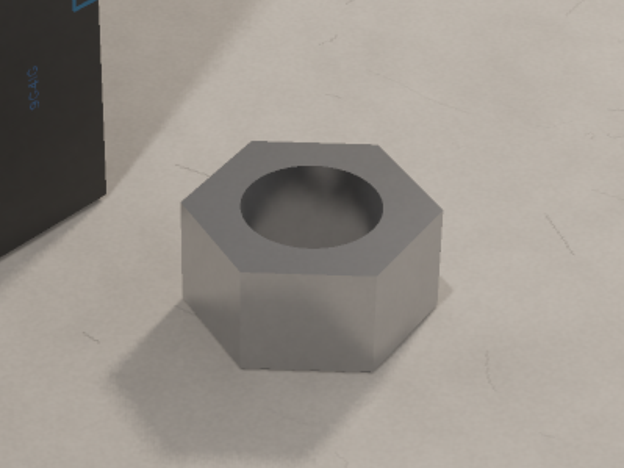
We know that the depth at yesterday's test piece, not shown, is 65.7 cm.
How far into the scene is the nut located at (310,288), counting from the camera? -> 33.1 cm
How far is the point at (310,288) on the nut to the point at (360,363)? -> 1.5 cm
